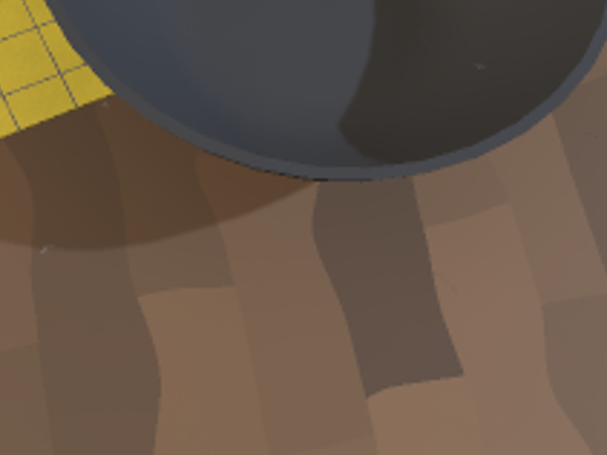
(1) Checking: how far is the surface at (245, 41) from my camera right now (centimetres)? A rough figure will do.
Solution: roughly 22 centimeters
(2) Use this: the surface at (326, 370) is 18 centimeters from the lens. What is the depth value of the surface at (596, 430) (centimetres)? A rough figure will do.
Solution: roughly 18 centimeters
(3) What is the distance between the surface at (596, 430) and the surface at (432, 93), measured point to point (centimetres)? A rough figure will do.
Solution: roughly 9 centimeters
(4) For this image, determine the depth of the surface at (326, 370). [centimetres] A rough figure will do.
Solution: 18 centimeters
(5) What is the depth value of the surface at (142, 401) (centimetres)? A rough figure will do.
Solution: roughly 17 centimeters
